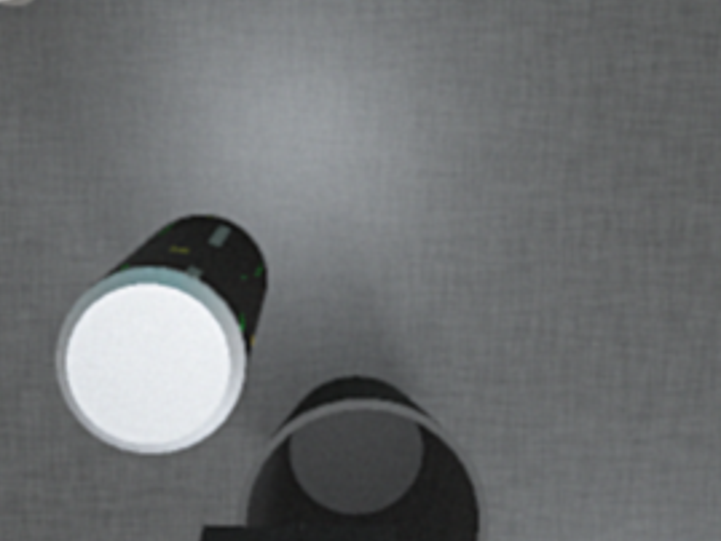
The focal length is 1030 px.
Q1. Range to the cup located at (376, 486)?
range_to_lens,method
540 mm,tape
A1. 540 mm.

